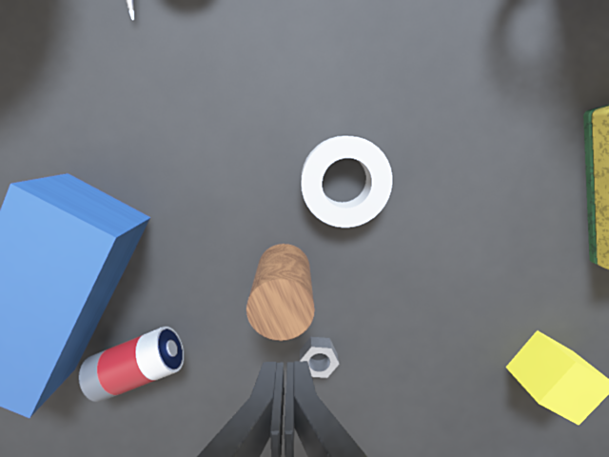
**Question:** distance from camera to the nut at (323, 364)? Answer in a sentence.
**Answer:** The nut at (323, 364) has a depth from the camera of 26.6 cm.

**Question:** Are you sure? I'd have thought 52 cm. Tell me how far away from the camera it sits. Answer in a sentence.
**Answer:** The camera sees the nut at (323, 364) at a depth of 26.6 cm.

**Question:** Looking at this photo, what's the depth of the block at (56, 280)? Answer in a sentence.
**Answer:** Measured from the camera, the block at (56, 280) is 19.7 cm away.

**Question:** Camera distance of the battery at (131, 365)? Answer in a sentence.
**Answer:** The distance from the camera to the battery at (131, 365) is 23.2 cm.

